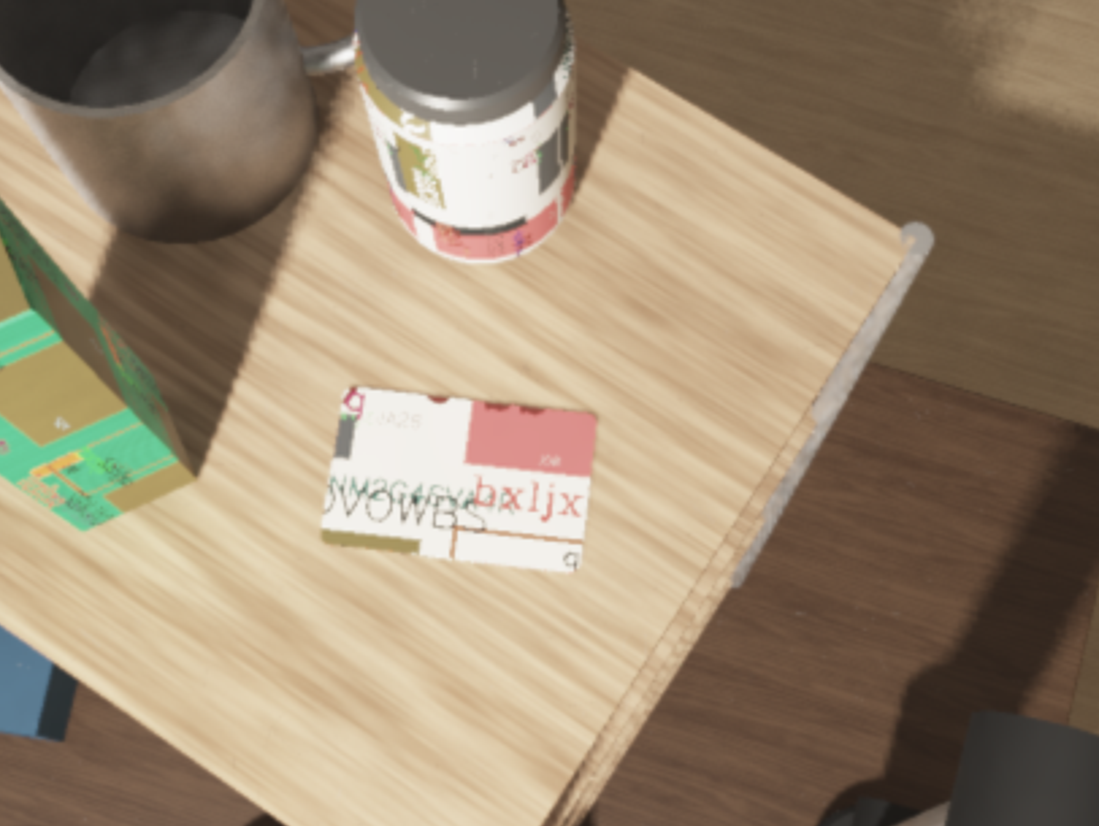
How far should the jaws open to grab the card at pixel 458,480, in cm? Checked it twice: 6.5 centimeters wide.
6.5

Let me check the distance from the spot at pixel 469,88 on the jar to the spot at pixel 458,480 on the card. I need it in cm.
18.5

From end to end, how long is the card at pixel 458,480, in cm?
10.6

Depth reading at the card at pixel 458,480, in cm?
69.6

